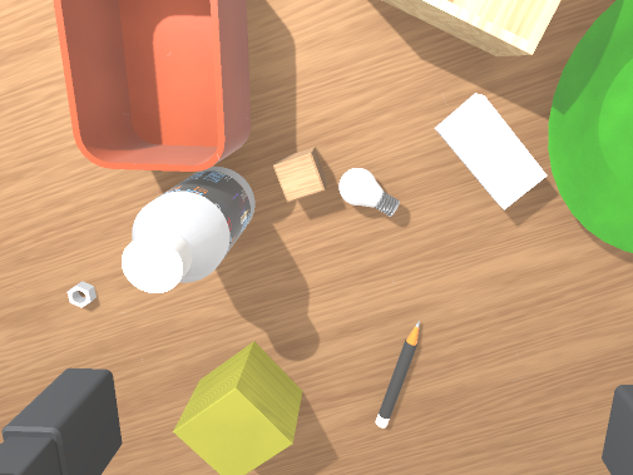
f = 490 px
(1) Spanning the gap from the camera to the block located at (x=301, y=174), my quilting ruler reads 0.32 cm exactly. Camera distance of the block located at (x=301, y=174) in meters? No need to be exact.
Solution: 0.32 cm can't be right. It looks like about 0.32 m.
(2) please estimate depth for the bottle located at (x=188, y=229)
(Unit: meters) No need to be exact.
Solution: I'd say 0.26 m.
